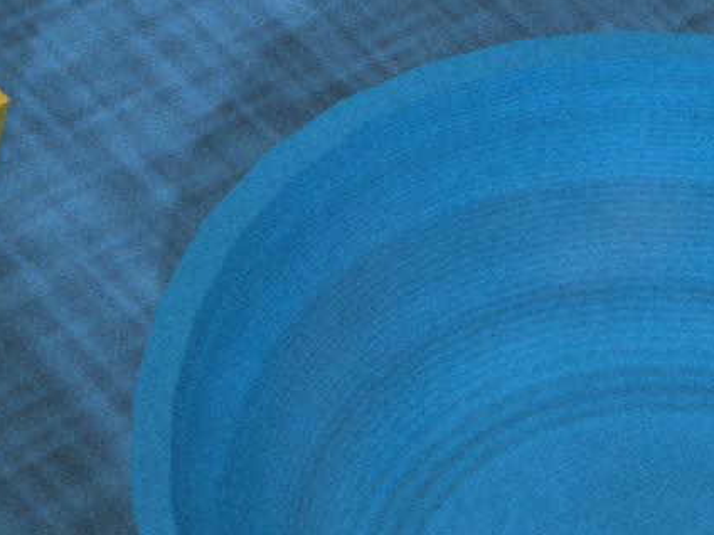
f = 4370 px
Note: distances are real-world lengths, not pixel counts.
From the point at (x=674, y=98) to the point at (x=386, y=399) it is 38 millimeters.
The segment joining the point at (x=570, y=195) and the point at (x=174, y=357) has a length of 51 millimeters.
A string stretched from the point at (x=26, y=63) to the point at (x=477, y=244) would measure 47 millimeters.
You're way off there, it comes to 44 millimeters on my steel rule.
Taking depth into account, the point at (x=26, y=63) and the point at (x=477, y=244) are 44 millimeters apart.
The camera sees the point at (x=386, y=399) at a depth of 342 millimeters.
